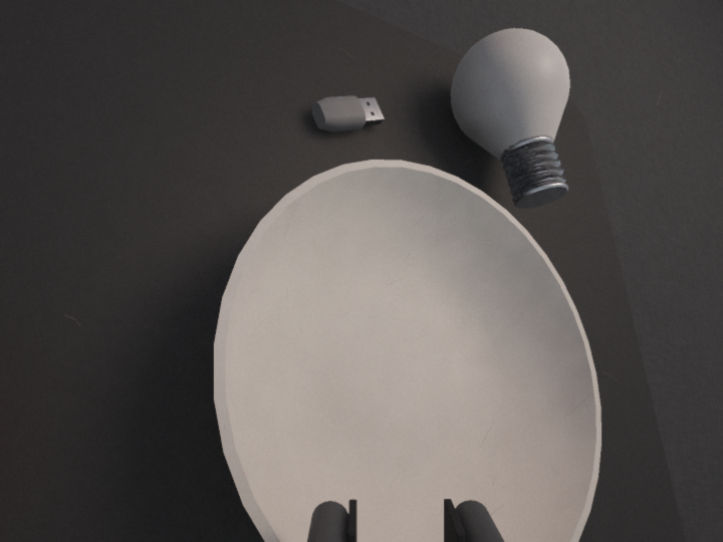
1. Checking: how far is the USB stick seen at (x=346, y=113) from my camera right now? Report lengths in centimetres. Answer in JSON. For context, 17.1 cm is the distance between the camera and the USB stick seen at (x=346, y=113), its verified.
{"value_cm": 17.1}
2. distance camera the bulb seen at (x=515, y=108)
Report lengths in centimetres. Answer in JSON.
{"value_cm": 17.8}
